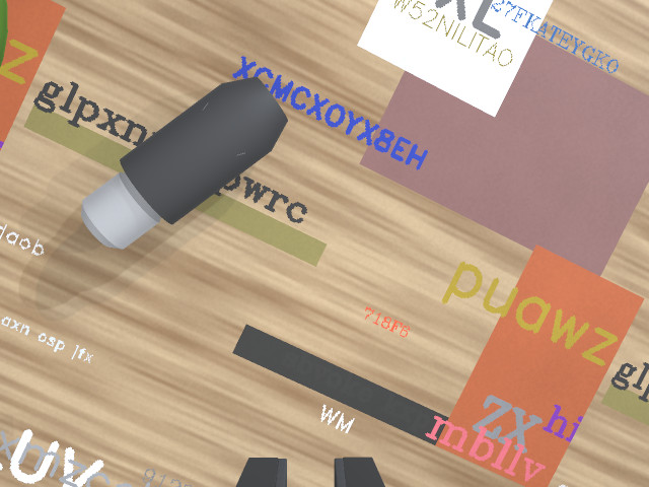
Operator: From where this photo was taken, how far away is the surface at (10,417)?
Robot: Approximately 15 centimeters.
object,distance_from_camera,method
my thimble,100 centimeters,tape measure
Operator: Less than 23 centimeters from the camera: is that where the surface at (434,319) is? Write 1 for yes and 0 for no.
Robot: 1
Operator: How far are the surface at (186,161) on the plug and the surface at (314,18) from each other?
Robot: Approximately 5 centimeters.
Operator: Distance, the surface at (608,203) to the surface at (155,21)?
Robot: Approximately 12 centimeters.
